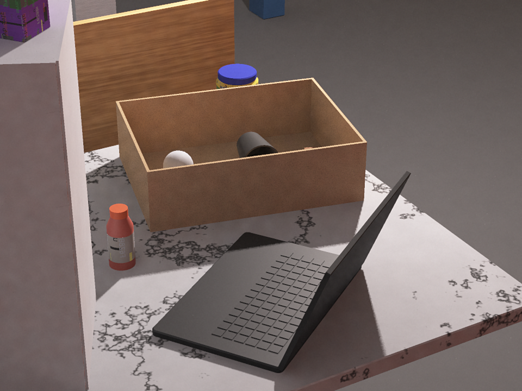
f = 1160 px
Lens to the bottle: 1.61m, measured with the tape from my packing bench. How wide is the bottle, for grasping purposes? 0.04m
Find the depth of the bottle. 1.61m
